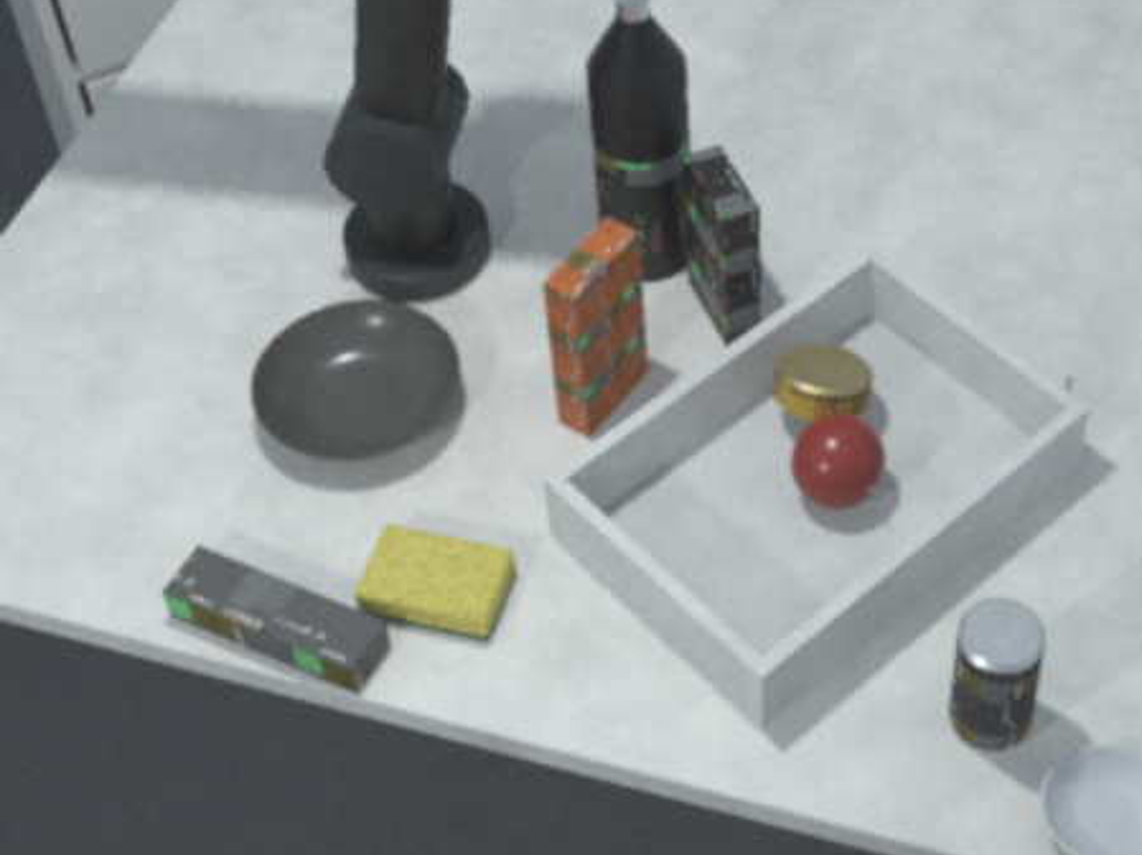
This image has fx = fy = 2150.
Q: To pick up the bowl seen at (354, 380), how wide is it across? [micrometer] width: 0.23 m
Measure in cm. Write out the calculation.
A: True size = 23.0 cm (from the question)
Answer: 23.0 cm
